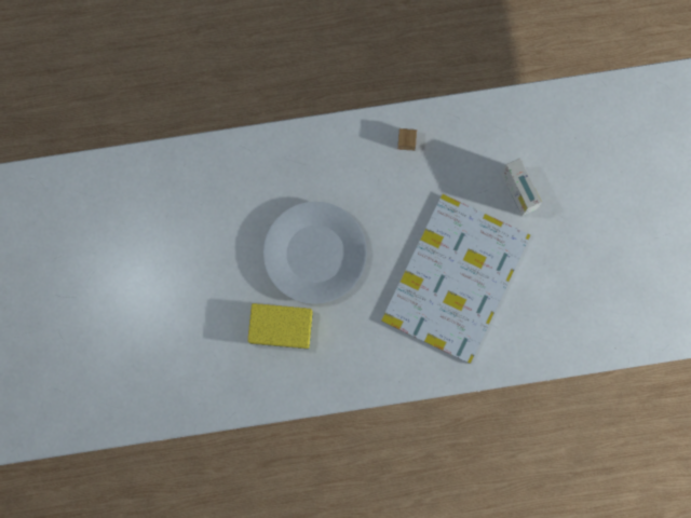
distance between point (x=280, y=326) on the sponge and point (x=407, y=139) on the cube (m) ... 0.38
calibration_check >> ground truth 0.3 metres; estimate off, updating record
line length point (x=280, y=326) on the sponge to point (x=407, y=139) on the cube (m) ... 0.3
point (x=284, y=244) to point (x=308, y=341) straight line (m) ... 0.14
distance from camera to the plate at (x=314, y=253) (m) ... 1.49
